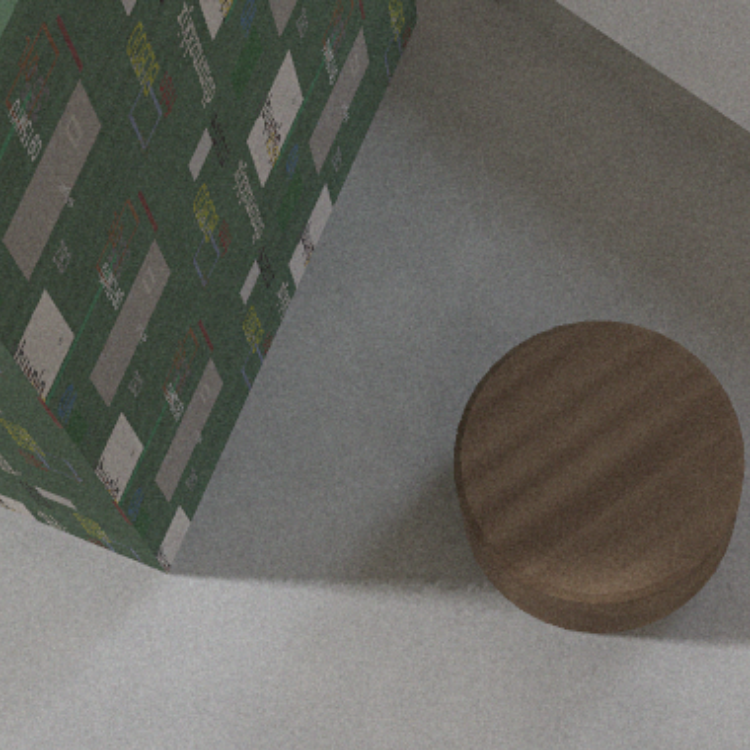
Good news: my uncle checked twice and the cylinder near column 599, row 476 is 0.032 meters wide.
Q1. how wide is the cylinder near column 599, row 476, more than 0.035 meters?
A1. no

